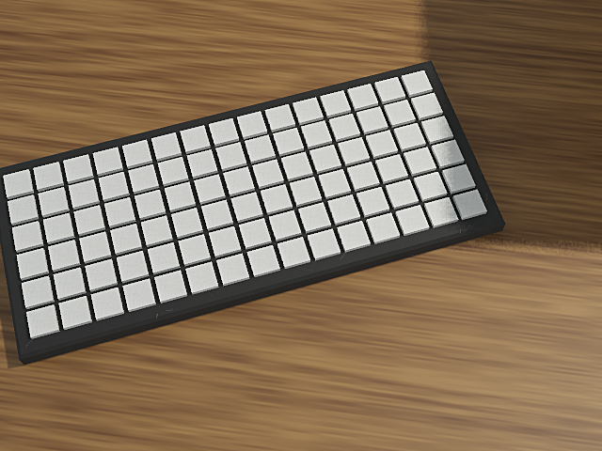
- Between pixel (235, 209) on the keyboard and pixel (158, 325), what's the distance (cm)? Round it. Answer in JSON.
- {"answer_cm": 8}
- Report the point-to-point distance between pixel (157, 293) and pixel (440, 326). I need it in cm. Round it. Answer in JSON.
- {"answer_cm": 17}
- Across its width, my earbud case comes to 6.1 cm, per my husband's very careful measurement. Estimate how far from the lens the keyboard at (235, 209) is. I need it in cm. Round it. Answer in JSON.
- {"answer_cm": 52}
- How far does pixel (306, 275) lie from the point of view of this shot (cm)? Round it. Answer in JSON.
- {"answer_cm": 51}
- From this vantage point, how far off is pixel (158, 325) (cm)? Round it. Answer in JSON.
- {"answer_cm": 50}
